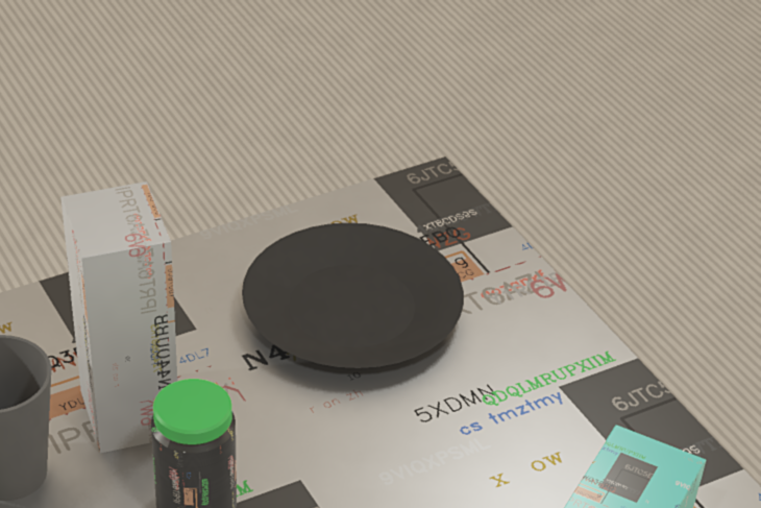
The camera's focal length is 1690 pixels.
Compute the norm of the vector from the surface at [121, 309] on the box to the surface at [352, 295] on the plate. Estimated: 0.31 m.
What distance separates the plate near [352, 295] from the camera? Looks like 1.54 m.
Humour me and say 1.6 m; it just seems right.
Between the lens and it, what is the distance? Approximately 1.54 m.
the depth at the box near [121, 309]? That's 1.31 m.
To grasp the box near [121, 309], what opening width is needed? The box near [121, 309]: about 0.08 m.
